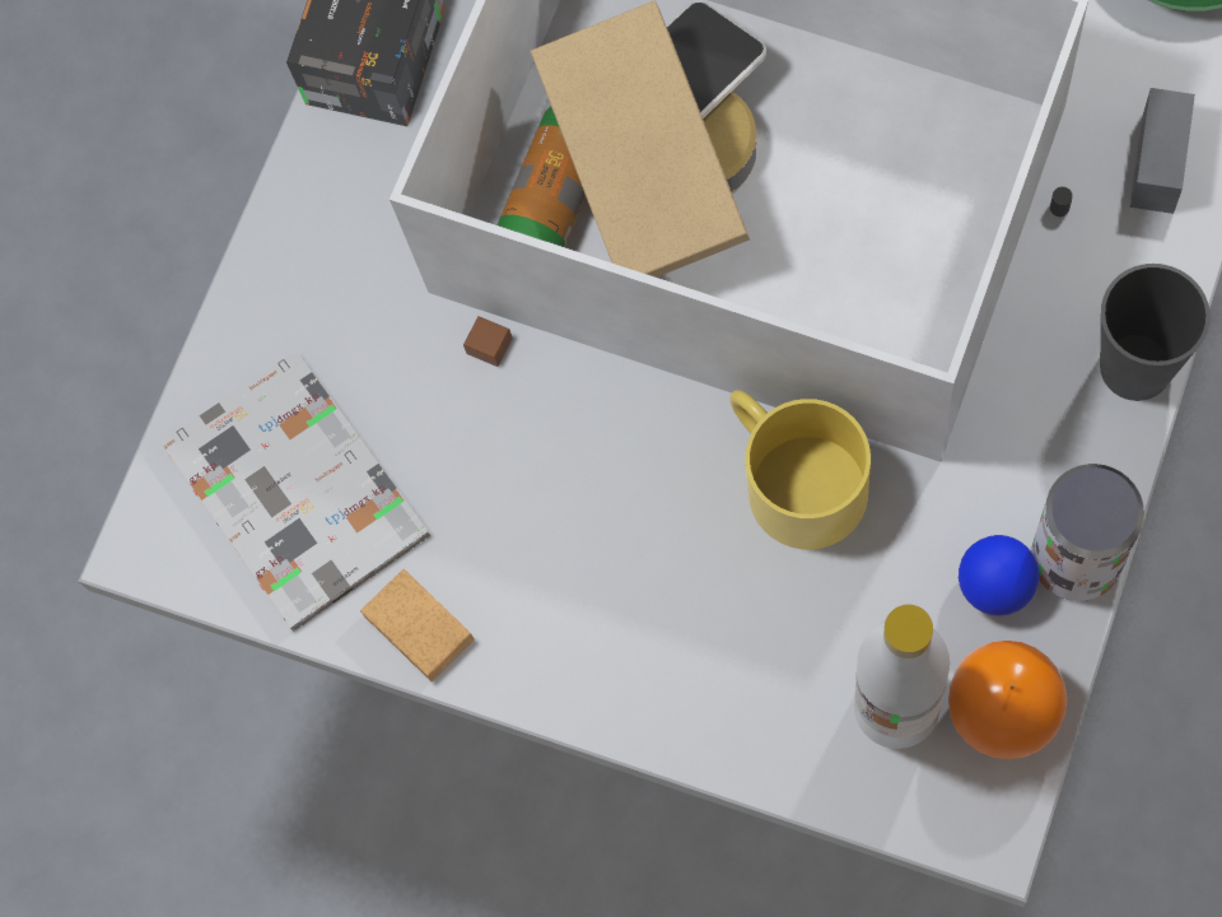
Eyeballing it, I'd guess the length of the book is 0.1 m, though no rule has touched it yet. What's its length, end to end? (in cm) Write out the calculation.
Depth ≈ 171.7 cm
Opposite edges: (229, 395), (361, 582)
Apparent size = √((361 − 229)² + (582 − 395)²) = 229 px
Focal length ≈ 2400 px
Actual size = depth × apparent size ÷ focal length = 171.7 × 229 ÷ 2400 = 16.4 cm
